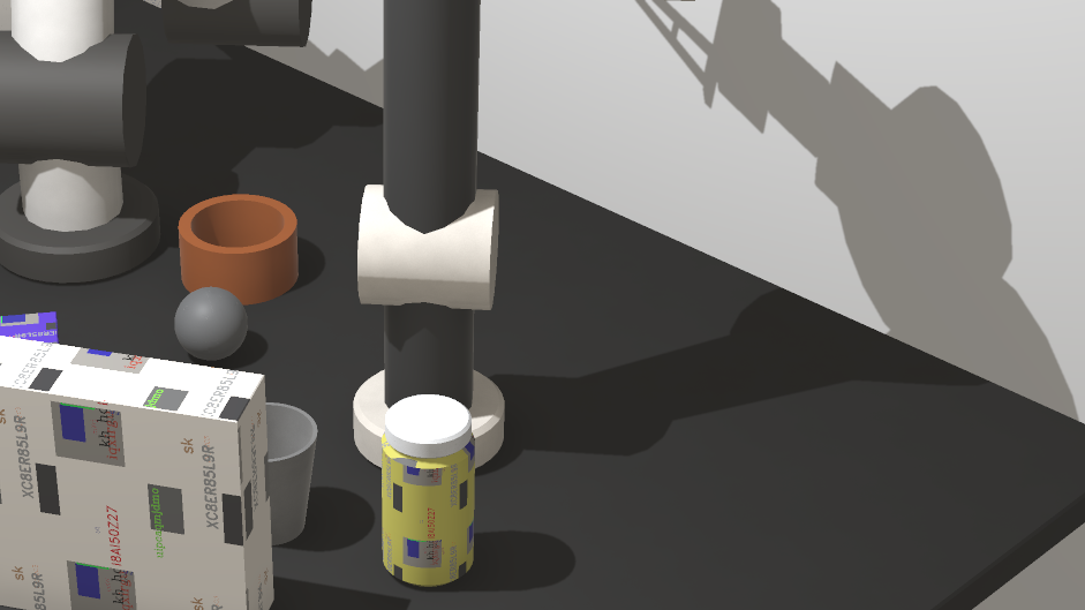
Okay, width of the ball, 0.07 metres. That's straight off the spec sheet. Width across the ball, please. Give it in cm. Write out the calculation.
Physical size = 7.0 cm (from the question)
There's nothing to calculate: the width is 7.0 cm.
